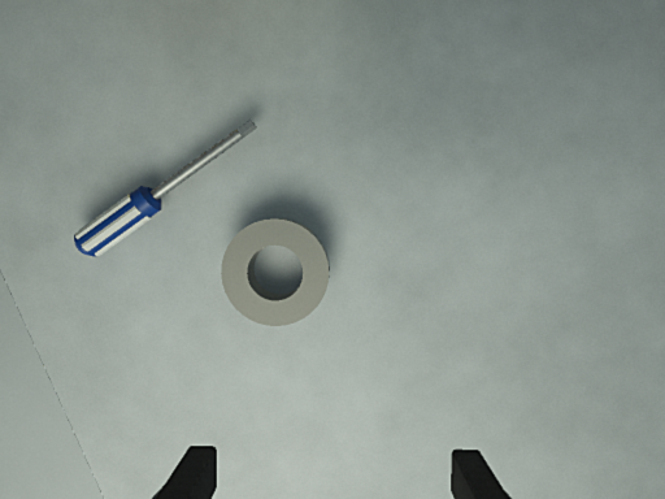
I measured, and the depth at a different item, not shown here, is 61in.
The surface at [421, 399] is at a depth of 9.9in.
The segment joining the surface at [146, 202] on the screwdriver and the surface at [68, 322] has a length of 3.9in.
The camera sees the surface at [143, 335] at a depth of 9.9in.
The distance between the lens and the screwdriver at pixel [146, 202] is 8.9in.
